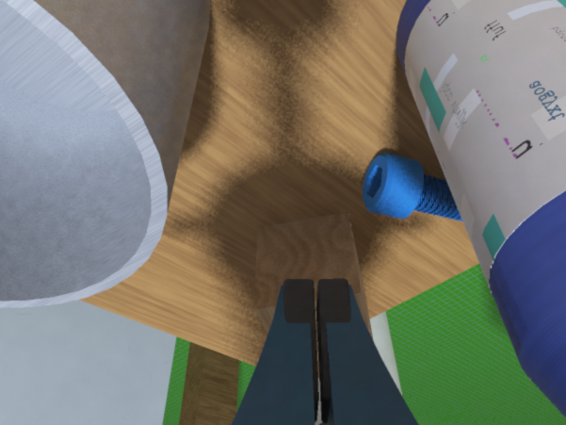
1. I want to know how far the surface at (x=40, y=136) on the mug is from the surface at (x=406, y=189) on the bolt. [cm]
13
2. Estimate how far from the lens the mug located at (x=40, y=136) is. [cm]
15.2
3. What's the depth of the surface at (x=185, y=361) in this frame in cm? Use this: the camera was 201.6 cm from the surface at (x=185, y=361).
201.6
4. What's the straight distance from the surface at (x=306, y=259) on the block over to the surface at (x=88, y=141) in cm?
9.1
